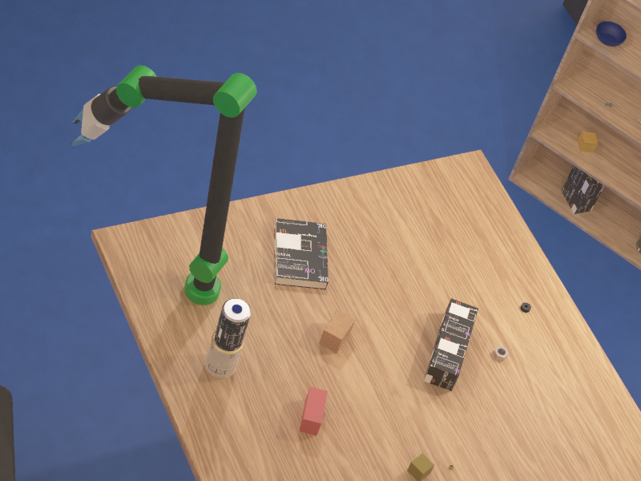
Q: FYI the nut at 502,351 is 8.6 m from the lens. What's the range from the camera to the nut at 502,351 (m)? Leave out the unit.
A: 8.6
